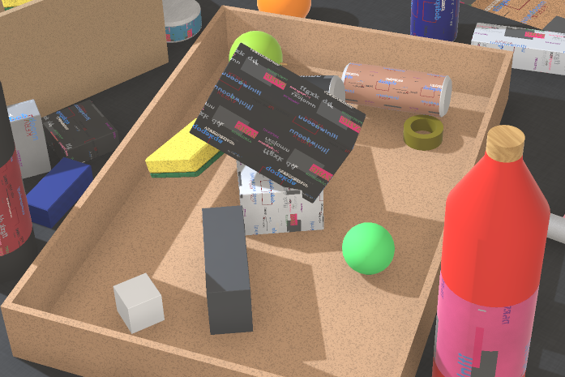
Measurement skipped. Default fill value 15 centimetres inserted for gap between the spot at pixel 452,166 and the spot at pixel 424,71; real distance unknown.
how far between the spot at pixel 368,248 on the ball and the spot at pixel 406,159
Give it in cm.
22.1 centimetres

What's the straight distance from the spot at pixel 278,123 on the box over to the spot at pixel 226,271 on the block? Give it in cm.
17 centimetres

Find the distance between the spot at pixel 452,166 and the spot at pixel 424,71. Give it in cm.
17.2 centimetres

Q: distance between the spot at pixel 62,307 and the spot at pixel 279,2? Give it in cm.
58.8 centimetres

